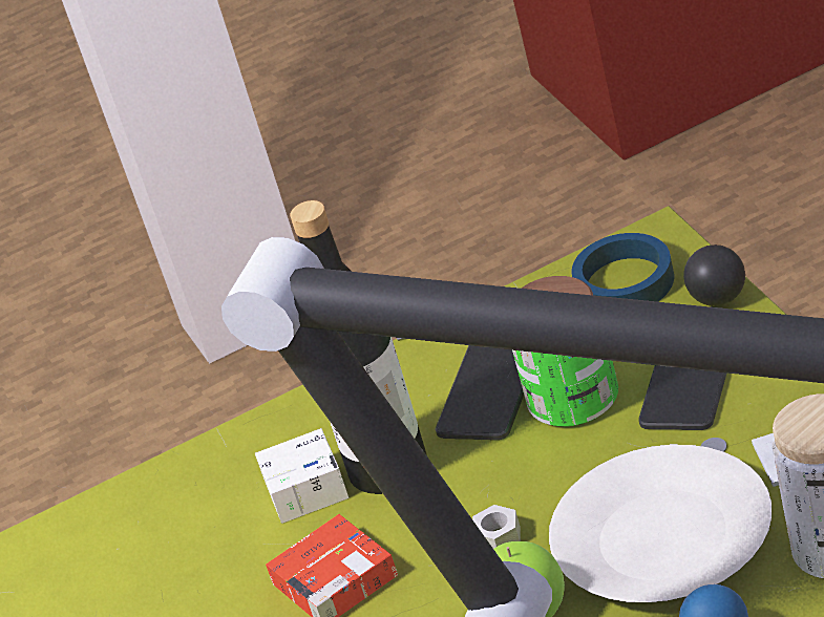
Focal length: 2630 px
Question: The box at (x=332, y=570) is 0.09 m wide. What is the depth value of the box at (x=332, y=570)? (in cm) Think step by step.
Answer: Actual span = 9.0 cm, as given
Endpoints: (290, 599), (373, 540)
Span in the image = sqrt((373 - 290)^2 + (599 - 540)^2) = 102 px
Depth = focal length * actual span / span in the image = 2630 * 9.0 / 102 = 232.1 cm
